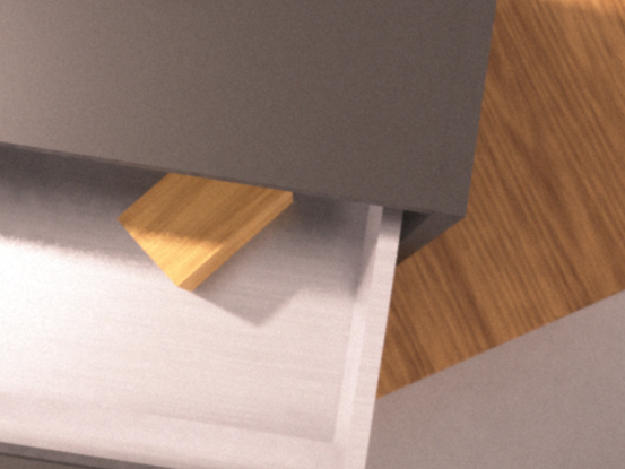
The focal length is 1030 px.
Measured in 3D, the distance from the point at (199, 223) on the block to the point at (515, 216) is 29cm.
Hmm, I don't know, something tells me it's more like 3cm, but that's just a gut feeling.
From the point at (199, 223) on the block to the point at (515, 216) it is 29cm.
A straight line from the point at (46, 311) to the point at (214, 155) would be 18cm long.
